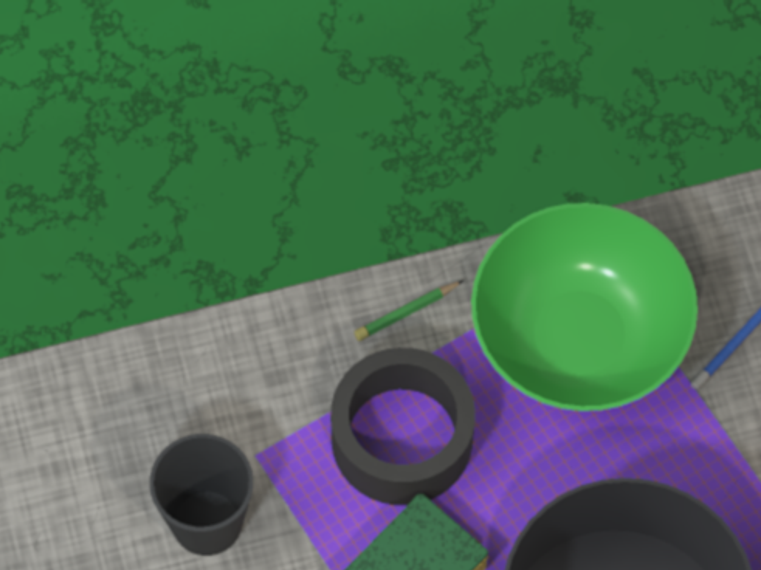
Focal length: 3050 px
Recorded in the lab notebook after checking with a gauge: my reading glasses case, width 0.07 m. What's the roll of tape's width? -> I'd say 0.1 m.
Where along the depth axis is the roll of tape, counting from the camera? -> 2.16 m or so.
